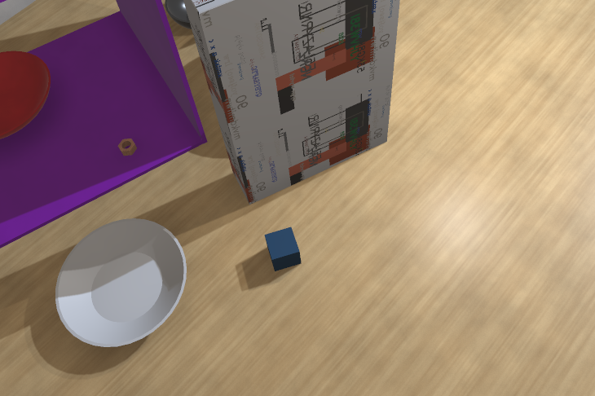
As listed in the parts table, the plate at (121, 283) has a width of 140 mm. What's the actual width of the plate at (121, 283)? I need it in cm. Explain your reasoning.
True size = 14.0 cm (your figure)
So the width is 14.0 cm.
